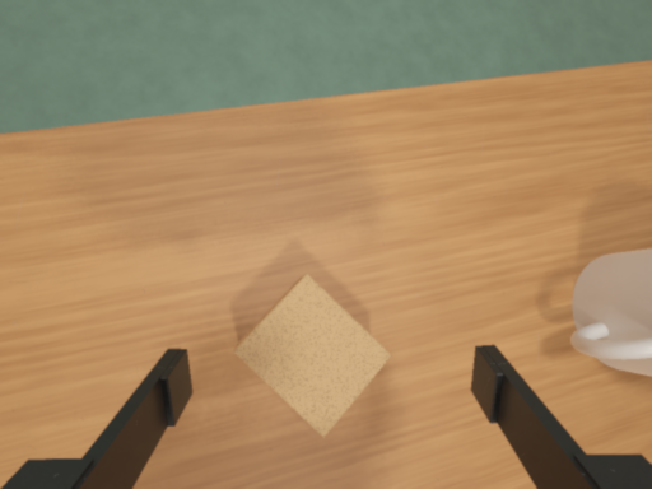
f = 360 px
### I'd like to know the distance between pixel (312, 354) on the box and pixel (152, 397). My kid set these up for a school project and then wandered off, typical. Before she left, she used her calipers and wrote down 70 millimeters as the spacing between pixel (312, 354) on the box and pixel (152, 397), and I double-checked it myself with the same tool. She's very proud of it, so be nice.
70 millimeters.

